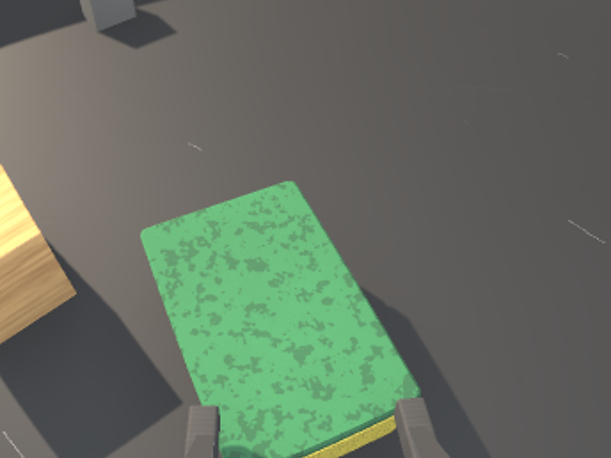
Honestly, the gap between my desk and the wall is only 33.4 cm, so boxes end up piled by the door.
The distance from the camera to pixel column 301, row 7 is 33 cm.
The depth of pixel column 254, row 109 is 26.4 cm.
